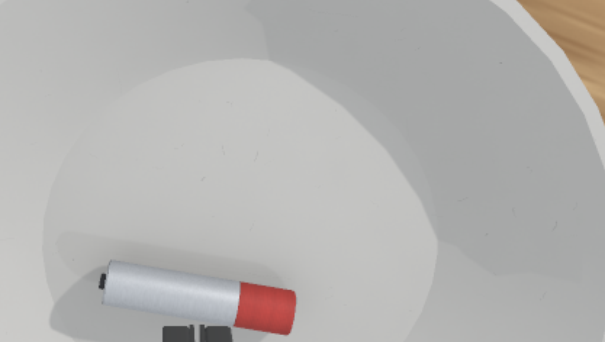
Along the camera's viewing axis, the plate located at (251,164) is 231 millimeters out.
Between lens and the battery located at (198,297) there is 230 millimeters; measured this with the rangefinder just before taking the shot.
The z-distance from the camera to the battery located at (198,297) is 230 millimeters.
